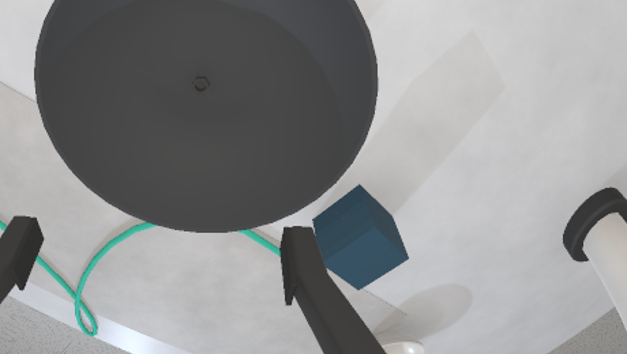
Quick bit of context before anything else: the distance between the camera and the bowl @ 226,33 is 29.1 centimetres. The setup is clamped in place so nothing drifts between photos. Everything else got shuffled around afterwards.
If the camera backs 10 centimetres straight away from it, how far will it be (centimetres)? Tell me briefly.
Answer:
That would be 39.1 centimetres.
